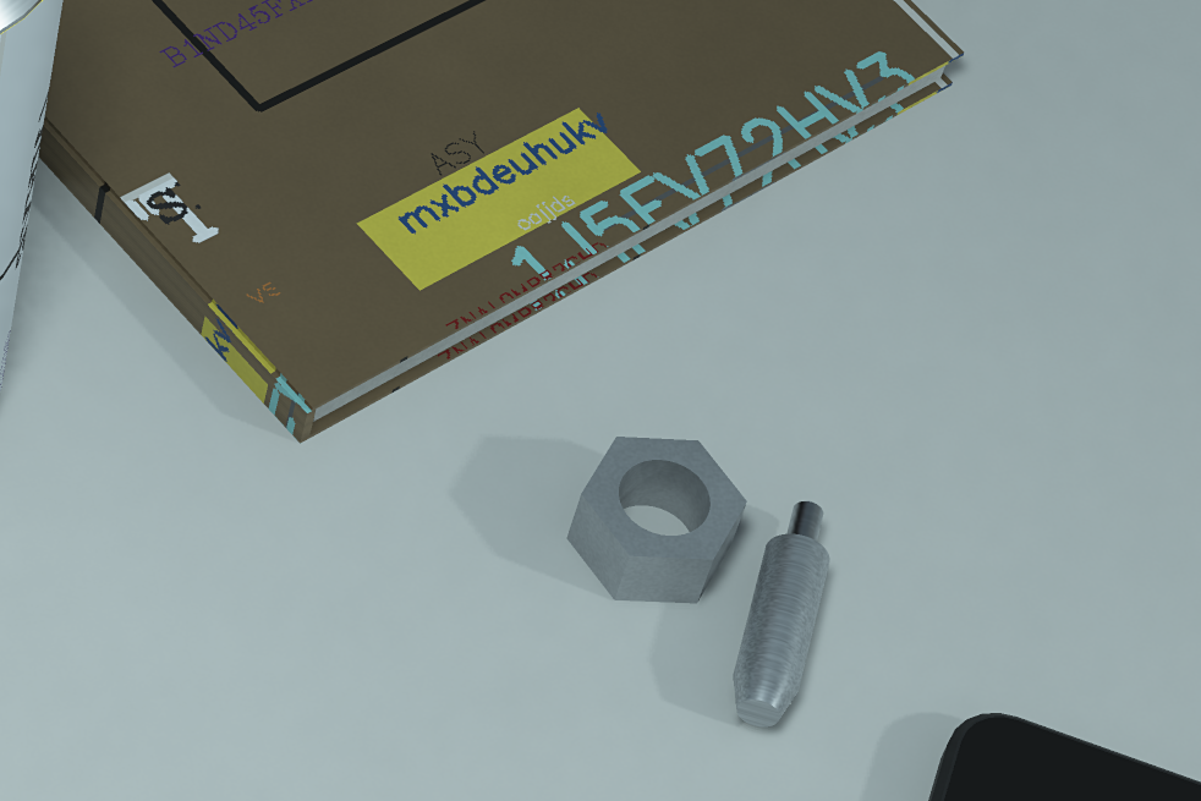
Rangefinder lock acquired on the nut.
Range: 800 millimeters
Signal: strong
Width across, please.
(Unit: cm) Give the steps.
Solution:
Distance from the camera = 80.0 cm, as given
Edge pixels: (589, 481), (721, 558)
Apparent size = sqrt((721 - 589)^2 + (558 - 481)^2) = 153 px
Focal length ≈ 4660 px
Real size = distance from the camera * apparent size / focal length = 80.0 * 153 / 4660 = 2.6 cm
